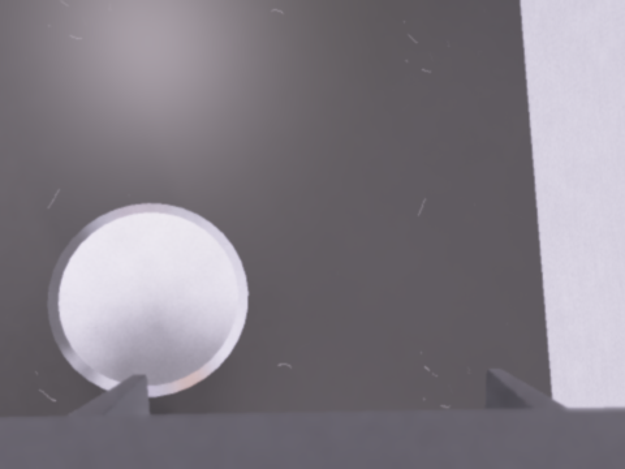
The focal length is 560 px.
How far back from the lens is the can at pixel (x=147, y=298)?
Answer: 18.9 cm.
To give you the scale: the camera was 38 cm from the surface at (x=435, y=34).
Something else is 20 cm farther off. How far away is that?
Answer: 58 cm.
